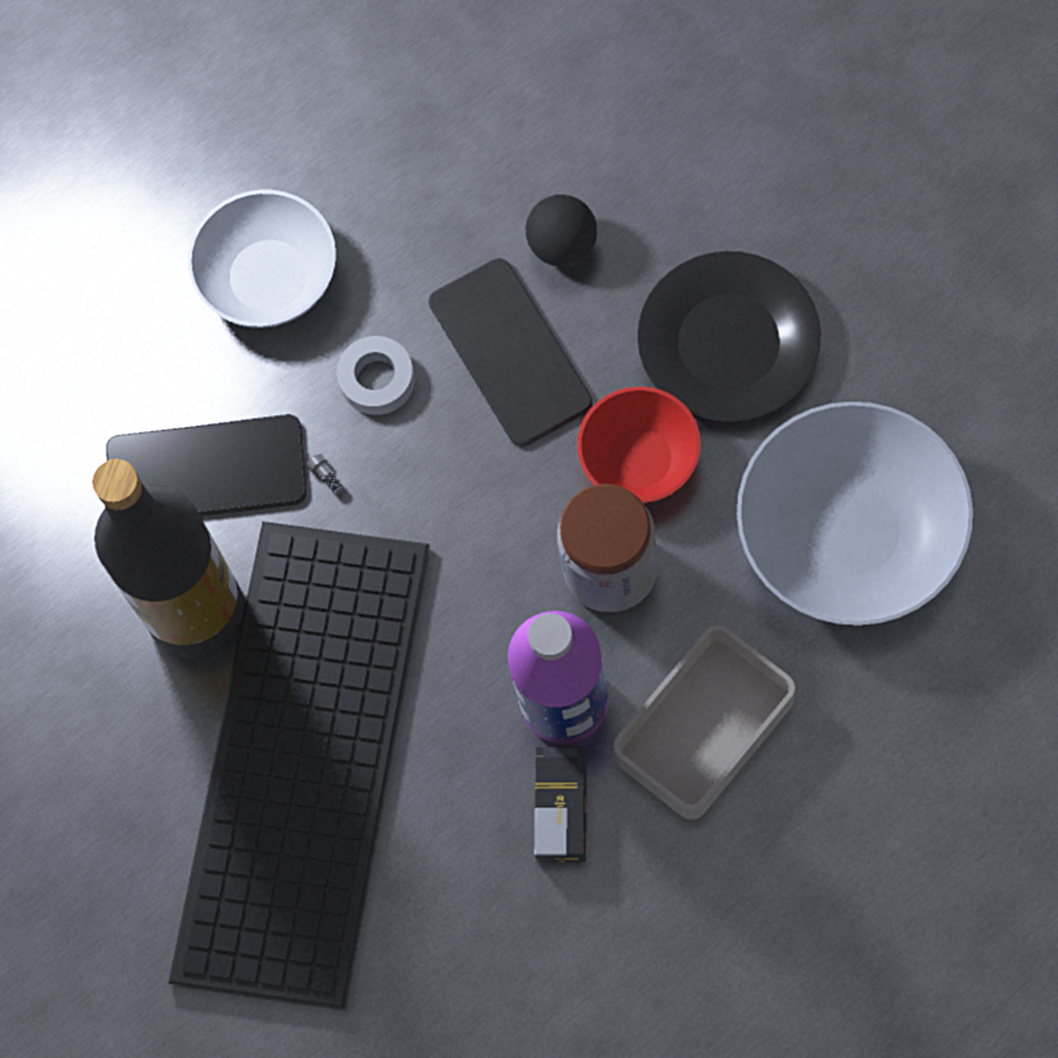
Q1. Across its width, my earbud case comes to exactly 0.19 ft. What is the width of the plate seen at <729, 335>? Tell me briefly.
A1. Looks like 0.5 ft.

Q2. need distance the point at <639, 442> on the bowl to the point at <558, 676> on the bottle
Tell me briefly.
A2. About 0.9 ft.

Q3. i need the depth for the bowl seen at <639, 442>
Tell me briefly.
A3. Roughly 7.2 ft from the viewpoint.

